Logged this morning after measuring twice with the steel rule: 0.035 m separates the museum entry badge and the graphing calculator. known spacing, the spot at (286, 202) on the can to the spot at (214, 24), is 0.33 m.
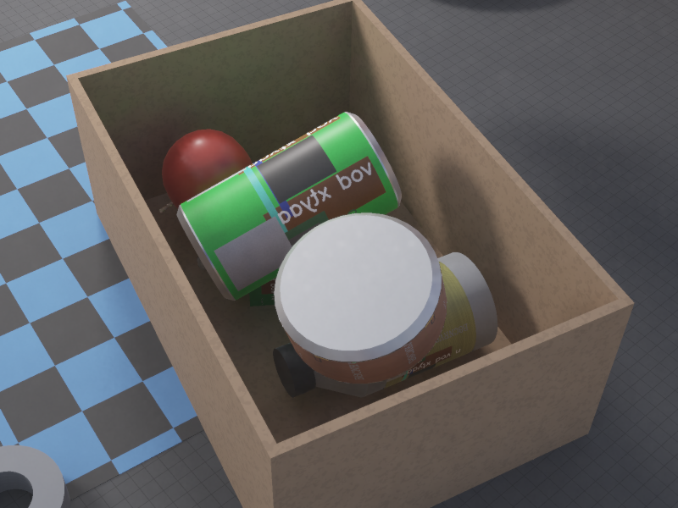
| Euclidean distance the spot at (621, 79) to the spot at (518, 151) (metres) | 0.13 |
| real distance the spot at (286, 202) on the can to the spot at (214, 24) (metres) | 0.33 |
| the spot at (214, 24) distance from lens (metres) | 0.87 |
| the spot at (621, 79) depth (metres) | 0.83 |
